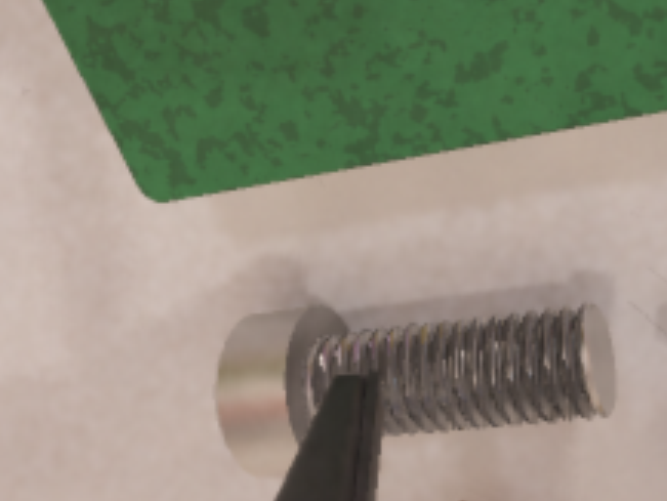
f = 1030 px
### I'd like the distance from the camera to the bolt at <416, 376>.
Around 0.179 meters.

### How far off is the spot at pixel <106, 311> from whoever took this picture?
Somewhere near 0.226 meters.

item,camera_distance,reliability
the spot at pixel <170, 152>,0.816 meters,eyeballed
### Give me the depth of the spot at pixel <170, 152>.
I'd say 0.161 meters.

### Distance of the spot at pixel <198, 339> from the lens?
Its depth is about 0.222 meters.

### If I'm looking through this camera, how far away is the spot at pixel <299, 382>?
About 0.187 meters.

